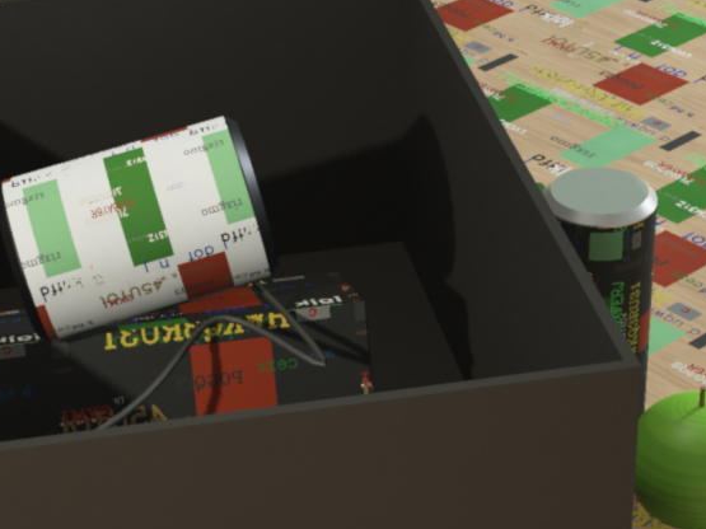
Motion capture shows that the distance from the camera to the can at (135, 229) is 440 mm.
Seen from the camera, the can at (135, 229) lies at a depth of 440 mm.
